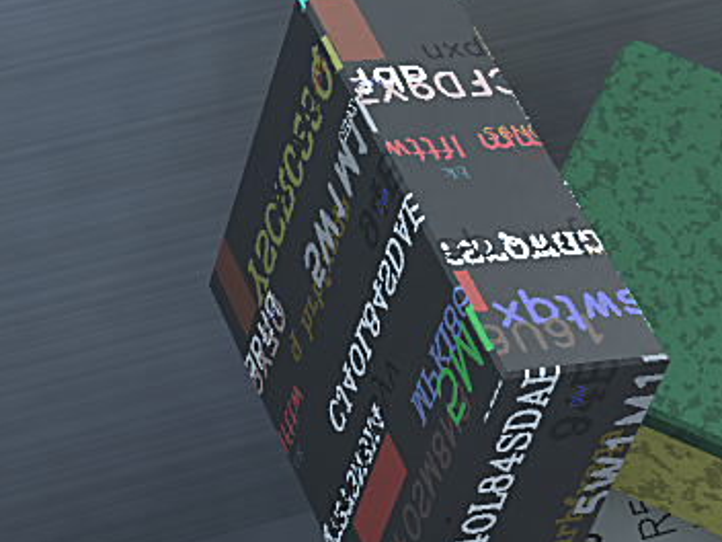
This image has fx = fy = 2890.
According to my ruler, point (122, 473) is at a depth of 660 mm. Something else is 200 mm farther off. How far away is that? 860 mm
